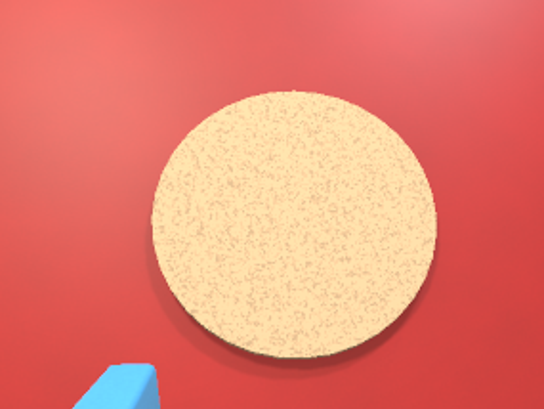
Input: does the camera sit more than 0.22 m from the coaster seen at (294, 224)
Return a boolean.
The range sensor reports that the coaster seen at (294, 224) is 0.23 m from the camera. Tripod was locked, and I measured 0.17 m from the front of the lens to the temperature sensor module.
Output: True
